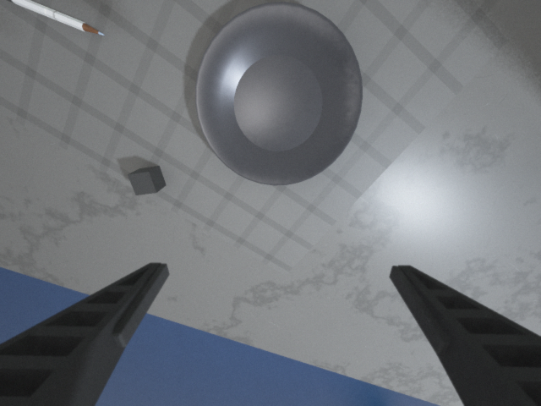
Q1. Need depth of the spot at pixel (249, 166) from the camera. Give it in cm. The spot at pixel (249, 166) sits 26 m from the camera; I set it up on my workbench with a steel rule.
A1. I think there's been a mix-up: it looks like 26.3 centimeters, not 26 m.

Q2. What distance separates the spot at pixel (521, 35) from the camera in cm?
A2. 21.9 centimeters

